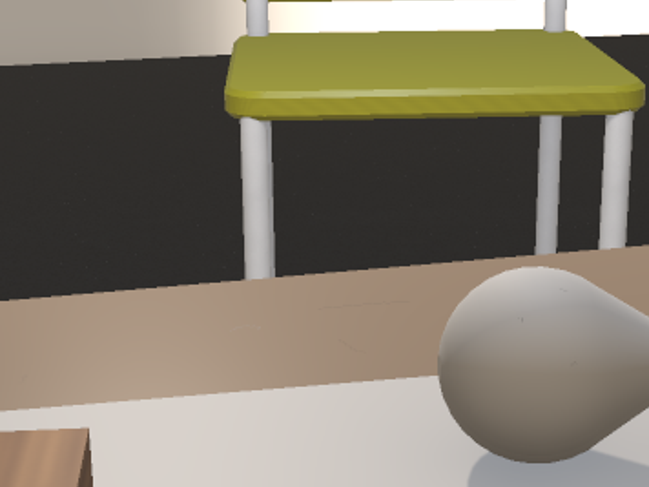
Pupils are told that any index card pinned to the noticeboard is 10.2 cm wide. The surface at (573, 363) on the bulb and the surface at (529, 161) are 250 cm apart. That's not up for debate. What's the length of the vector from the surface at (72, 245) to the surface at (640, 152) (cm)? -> It comes to 113 cm.
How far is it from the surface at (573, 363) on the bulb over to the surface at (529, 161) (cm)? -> I'll go with the given 250 cm.
